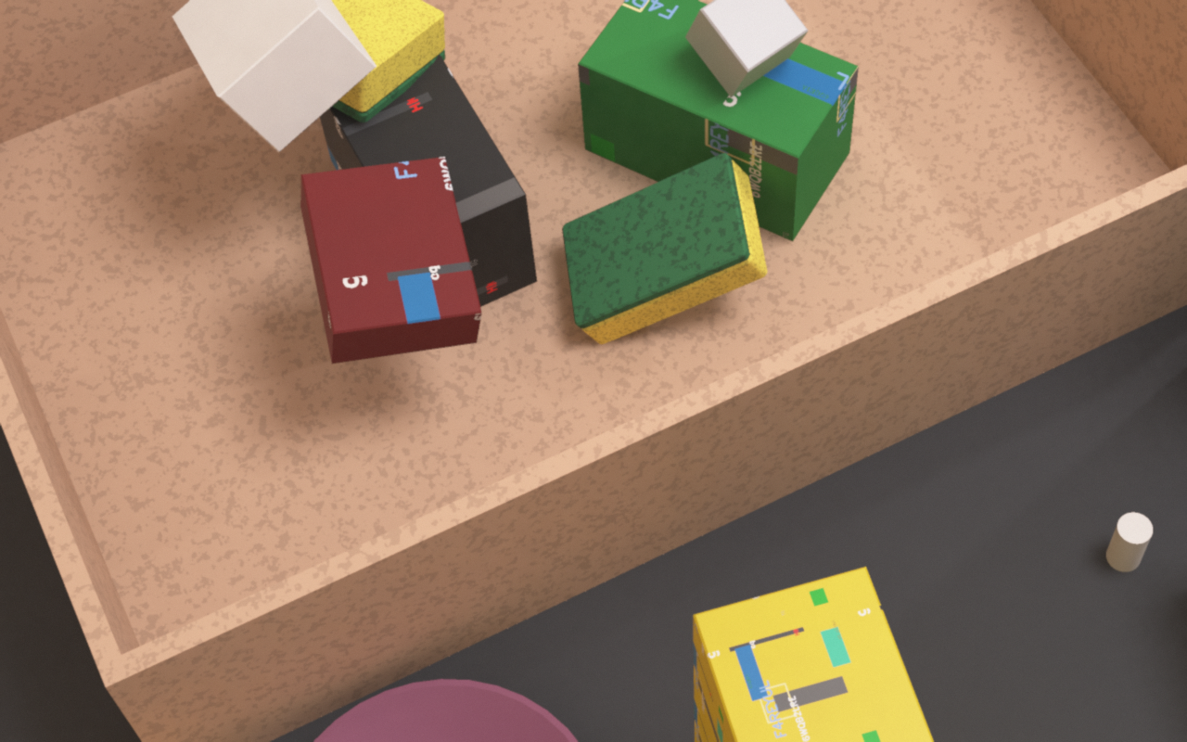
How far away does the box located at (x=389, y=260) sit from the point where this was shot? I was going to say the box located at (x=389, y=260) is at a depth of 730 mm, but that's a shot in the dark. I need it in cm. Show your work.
Actual span ≈ 7.1 cm
Edges: (313, 273), (464, 243)
Apparent span = √((464 - 313)² + (273 - 243)²) = 154 px
Focal length ≈ 2020 px
Distance from the camera = focal length · actual span / apparent span = 2020 · 7.1 / 154 = 93.1 cm
